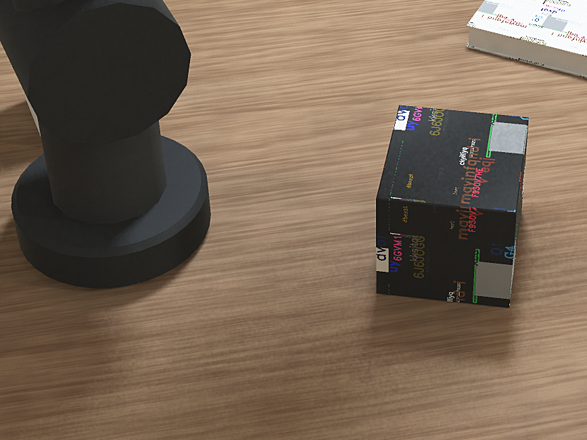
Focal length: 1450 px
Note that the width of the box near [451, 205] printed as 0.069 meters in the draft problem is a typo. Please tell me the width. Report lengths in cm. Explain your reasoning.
Depth ≈ 87.6 cm
Endpoints: (377, 197), (520, 212)
Size in the image = √((520 − 377)² + (212 − 197)²) = 144 px
Physical size = depth × size in the image / focal length = 87.6 × 144 / 1450 = 8.7 cm
